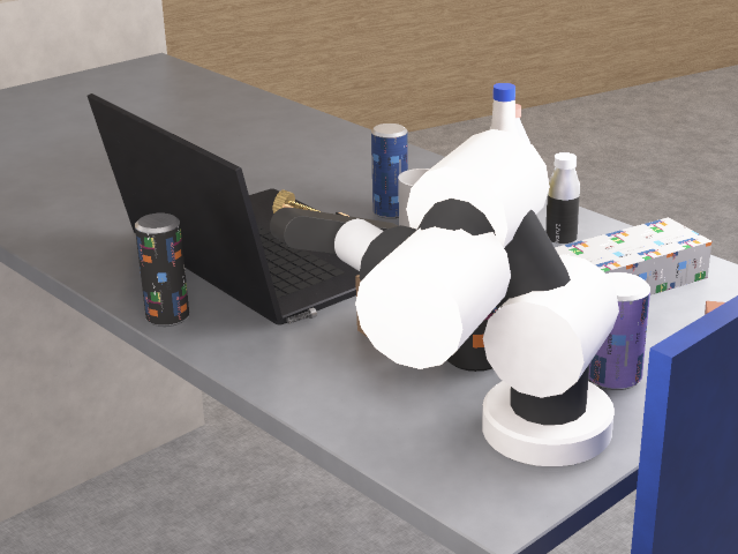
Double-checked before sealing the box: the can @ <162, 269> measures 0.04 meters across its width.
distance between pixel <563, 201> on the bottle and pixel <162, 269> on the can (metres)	0.44
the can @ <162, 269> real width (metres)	0.04
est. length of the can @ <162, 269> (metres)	0.11
